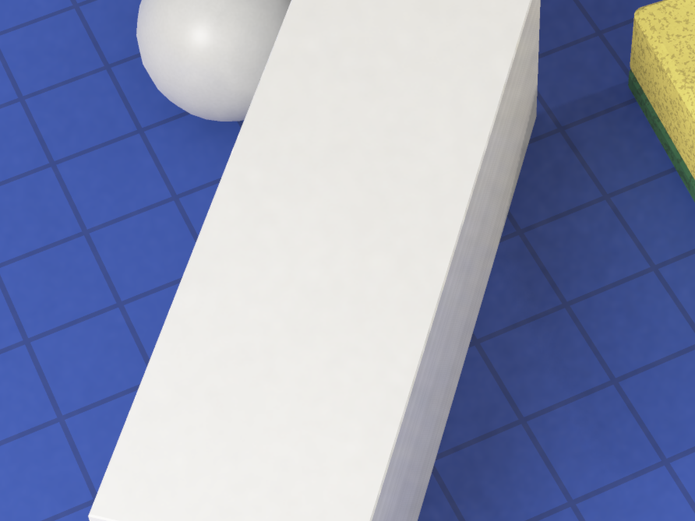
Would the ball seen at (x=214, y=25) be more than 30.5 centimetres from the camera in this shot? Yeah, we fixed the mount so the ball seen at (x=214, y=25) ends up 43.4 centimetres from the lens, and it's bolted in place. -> yes
